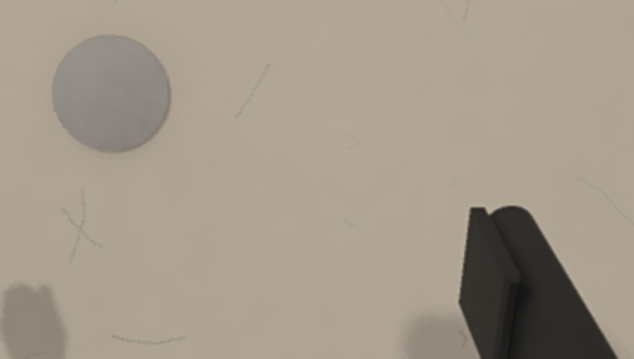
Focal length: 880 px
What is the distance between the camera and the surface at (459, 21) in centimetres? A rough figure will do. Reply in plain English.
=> Along the camera's viewing axis, the surface at (459, 21) is 21 centimeters out.
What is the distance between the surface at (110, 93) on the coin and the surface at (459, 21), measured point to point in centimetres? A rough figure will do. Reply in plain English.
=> A straight line from the surface at (110, 93) on the coin to the surface at (459, 21) would be 8 centimeters long.
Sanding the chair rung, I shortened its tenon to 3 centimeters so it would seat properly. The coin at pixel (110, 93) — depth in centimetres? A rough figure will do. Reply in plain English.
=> In camera coordinates, the coin at pixel (110, 93) has a depth of 19 centimeters.
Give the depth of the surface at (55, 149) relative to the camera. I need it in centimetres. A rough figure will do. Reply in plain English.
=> The camera depth at the surface at (55, 149) is 19 centimeters.
